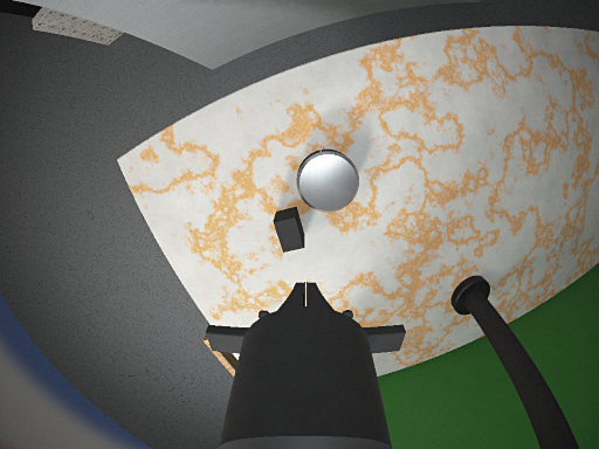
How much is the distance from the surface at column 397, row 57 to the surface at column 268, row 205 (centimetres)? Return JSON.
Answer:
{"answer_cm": 29.3}
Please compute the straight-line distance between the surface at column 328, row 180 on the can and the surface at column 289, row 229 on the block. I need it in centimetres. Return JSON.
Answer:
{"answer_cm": 8.5}
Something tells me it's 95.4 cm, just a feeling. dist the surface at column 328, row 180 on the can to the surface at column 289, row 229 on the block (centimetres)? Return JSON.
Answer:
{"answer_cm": 8.5}
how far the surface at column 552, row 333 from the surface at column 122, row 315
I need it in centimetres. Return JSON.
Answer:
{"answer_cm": 250.7}
